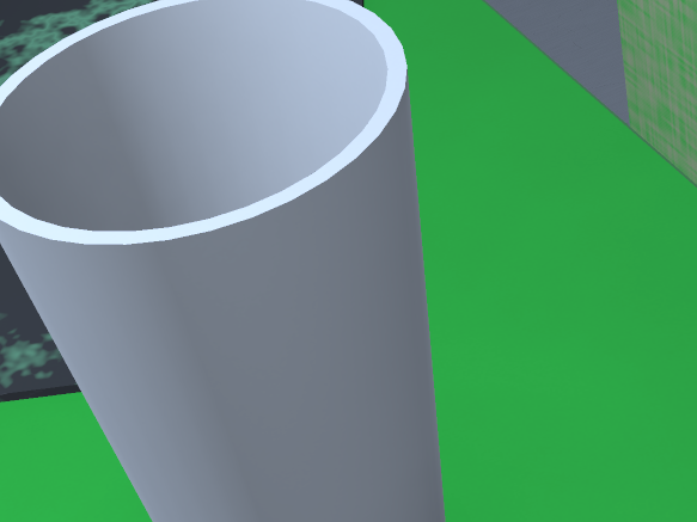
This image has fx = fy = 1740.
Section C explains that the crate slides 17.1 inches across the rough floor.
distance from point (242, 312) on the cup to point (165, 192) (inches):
2.5
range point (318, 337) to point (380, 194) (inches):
0.9
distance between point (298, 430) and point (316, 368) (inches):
0.5
